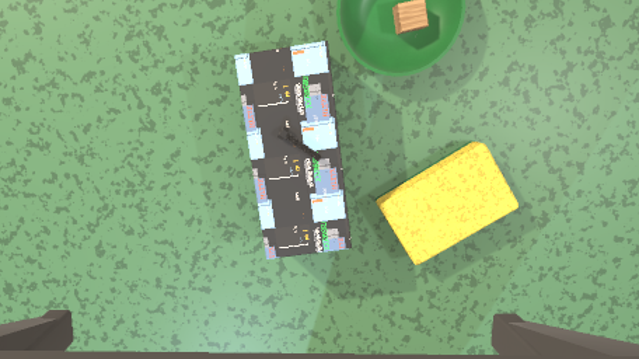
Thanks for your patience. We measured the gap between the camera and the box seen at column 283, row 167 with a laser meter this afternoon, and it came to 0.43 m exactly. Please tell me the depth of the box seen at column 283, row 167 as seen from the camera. 0.43 m
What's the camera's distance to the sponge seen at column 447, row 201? roughly 0.49 m
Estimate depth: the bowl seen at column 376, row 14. roughly 0.483 m
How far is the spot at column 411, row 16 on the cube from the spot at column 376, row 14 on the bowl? roughly 0.037 m
